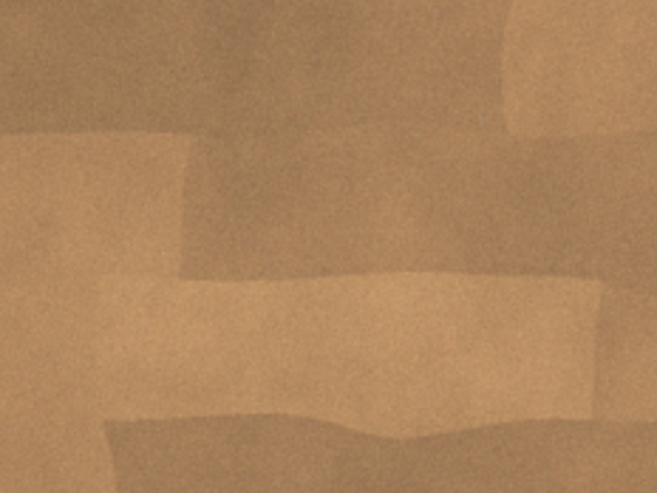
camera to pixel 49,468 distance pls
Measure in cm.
33.7
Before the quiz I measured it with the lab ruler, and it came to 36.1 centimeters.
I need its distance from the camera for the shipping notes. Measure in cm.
36.1
